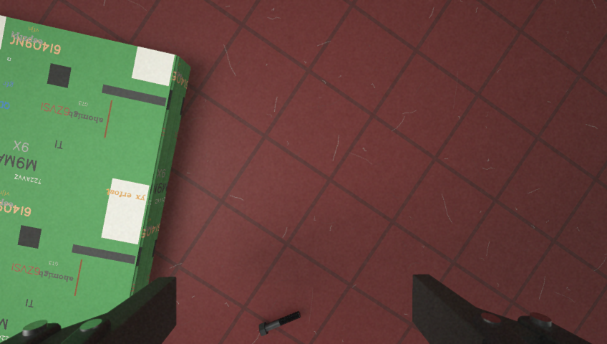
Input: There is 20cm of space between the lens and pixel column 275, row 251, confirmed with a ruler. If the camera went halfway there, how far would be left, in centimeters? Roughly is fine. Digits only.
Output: 10
